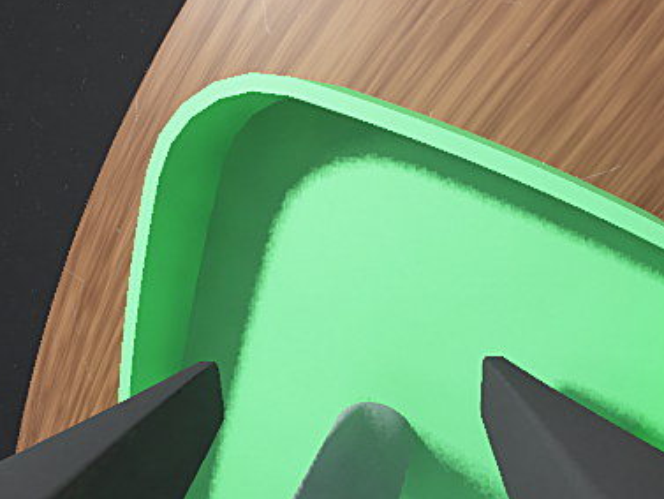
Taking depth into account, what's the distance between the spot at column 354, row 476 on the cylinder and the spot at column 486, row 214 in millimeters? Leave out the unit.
93

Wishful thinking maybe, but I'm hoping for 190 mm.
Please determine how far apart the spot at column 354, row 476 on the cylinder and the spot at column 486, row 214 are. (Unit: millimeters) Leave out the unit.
93

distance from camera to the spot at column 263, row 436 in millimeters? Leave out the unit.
210

